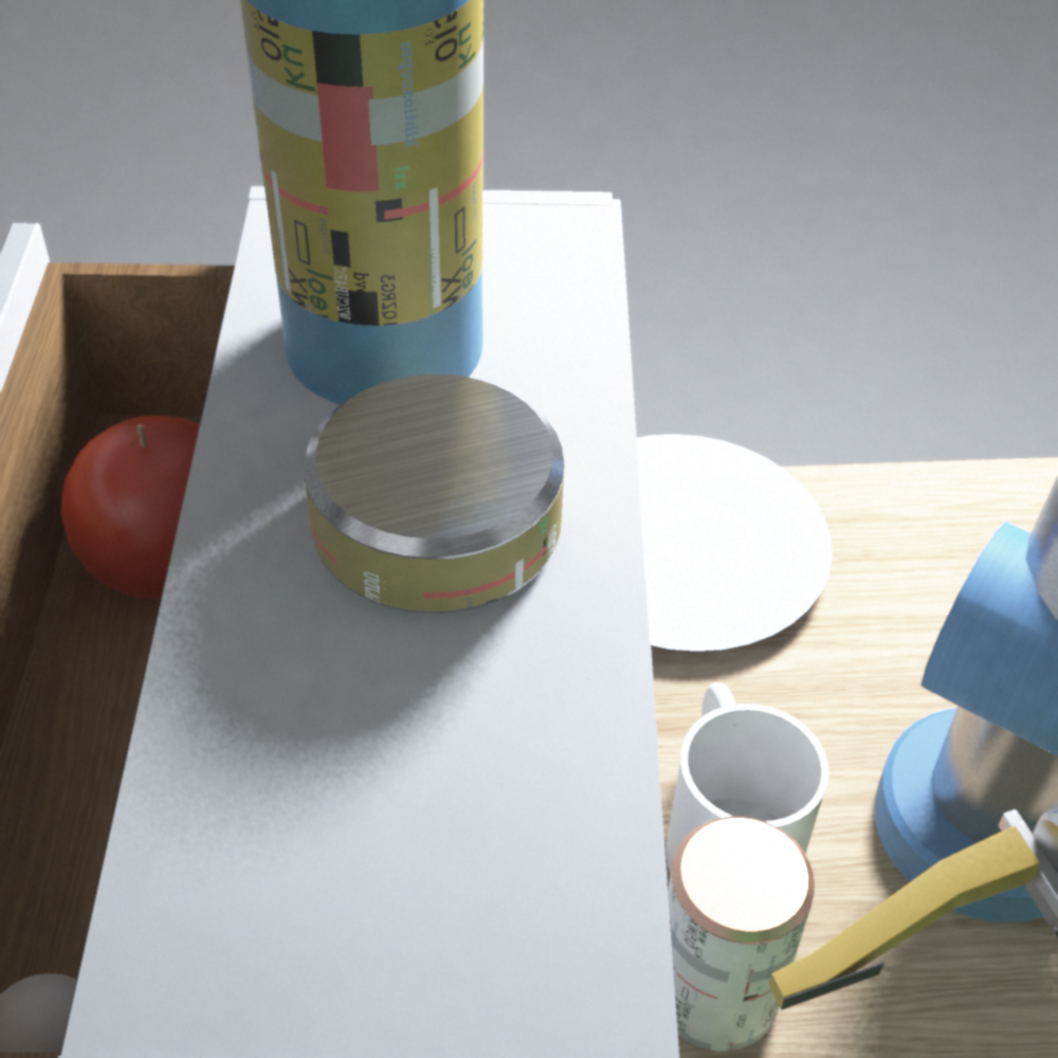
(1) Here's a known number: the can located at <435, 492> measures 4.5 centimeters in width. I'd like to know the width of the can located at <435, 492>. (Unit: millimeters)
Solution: 45 millimeters.
